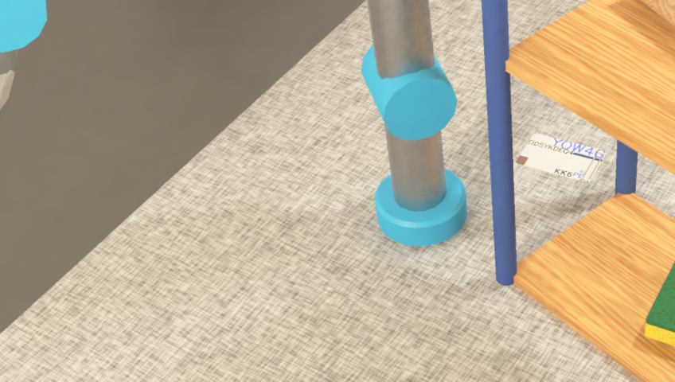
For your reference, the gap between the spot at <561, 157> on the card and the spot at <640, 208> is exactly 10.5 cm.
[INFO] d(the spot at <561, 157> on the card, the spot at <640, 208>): 10.5 cm
